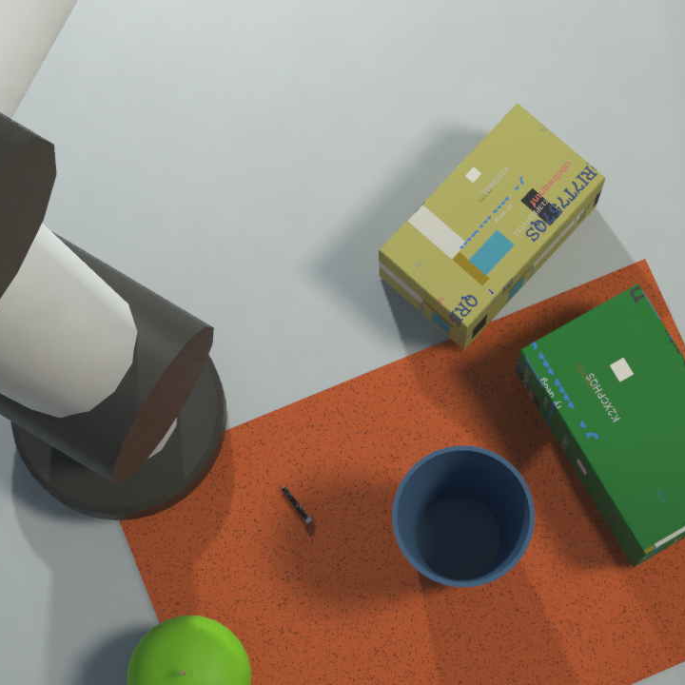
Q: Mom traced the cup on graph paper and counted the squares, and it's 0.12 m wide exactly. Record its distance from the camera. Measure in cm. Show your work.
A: Real size = 12.0 cm (your figure)
Opposite edges: (392, 516), (534, 516)
Apparent size = 534 - 392 = 142 px
Focal length ≈ 2060 px
Depth = focal length · real size / apparent size = 2060 · 12.0 / 142 = 174.1 cm
